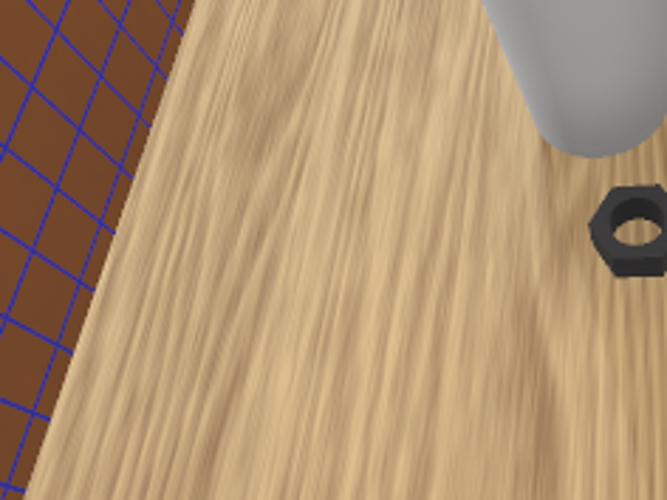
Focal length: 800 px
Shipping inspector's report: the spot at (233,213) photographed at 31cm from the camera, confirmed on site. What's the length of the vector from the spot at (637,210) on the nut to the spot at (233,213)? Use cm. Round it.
15

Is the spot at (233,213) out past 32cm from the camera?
Nope

